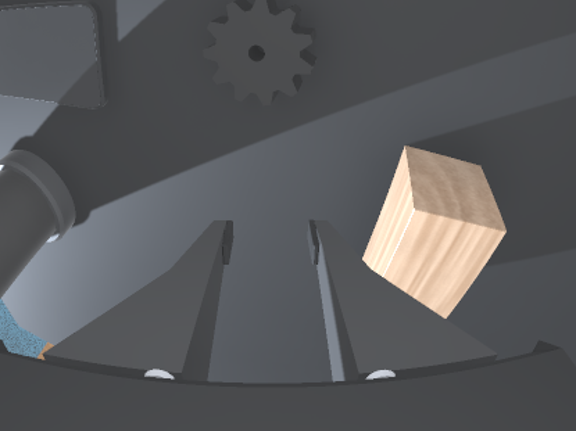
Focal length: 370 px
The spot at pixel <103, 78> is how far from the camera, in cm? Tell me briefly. It's roughly 19.2 cm from the lens.
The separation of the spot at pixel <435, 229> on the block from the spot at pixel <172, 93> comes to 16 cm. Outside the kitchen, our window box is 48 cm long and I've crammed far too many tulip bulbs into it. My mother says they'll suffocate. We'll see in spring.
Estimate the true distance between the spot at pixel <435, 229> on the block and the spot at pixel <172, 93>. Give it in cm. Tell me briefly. I get 16 cm.
